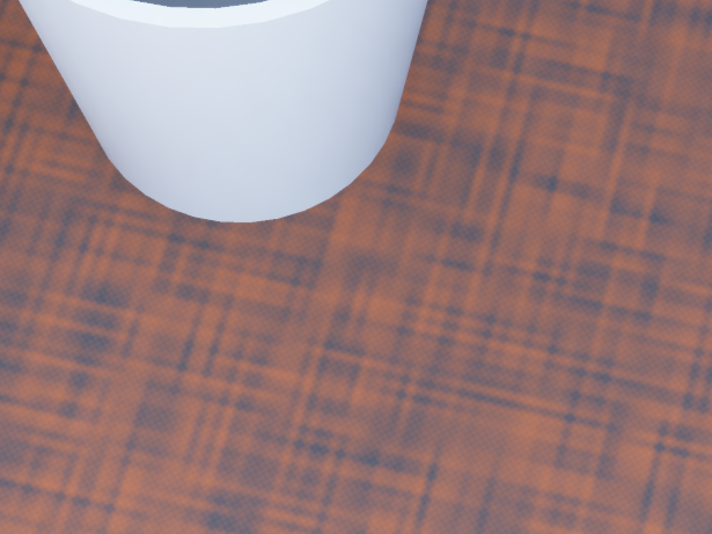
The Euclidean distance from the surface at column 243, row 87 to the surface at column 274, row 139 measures 0.023 m.
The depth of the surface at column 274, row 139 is 0.409 m.
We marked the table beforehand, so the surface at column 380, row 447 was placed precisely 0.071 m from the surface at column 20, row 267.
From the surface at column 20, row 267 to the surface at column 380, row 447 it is 0.071 m.
